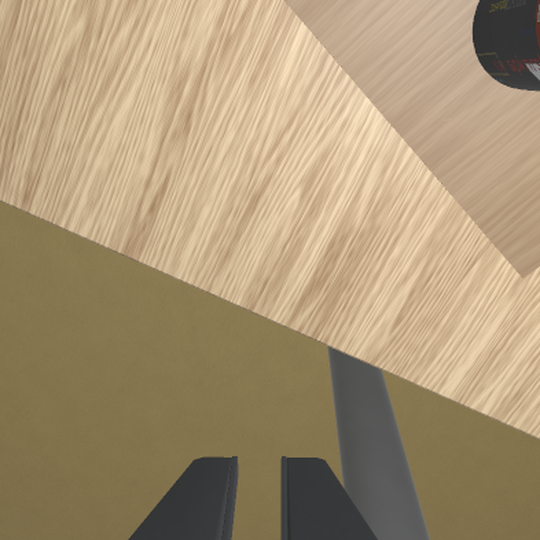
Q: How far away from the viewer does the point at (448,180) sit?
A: Approximately 30.1 centimetres
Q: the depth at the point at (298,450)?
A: Approximately 125.1 centimetres
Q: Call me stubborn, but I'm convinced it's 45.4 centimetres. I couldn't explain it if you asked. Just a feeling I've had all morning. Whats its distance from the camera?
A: Approximately 125.1 centimetres
